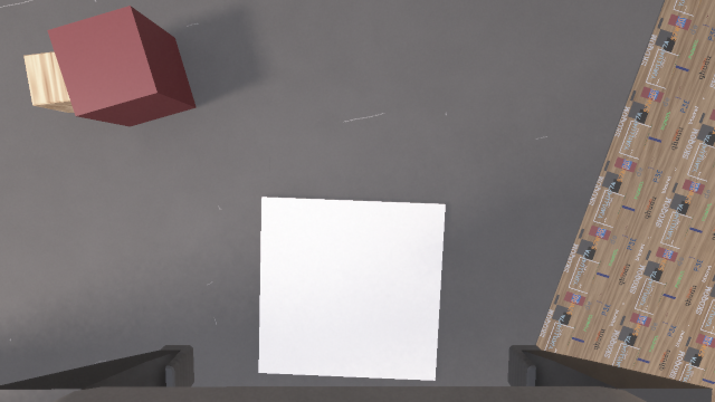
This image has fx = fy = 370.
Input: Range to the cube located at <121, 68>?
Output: approximately 17 centimeters
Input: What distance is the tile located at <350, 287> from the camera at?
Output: approximately 21.5 centimeters
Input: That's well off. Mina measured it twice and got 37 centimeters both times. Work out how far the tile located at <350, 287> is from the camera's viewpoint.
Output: 37 centimeters
